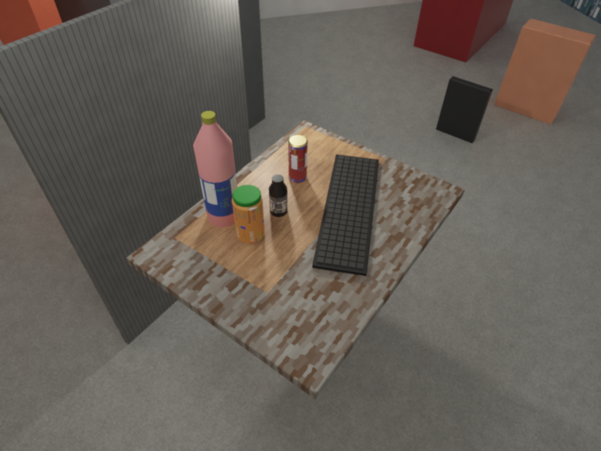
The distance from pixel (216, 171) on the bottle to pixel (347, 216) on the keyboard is 365 millimetres.
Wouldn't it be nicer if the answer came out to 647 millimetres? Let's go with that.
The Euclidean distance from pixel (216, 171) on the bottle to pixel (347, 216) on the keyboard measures 365 millimetres.
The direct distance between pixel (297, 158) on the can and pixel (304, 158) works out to 21 millimetres.
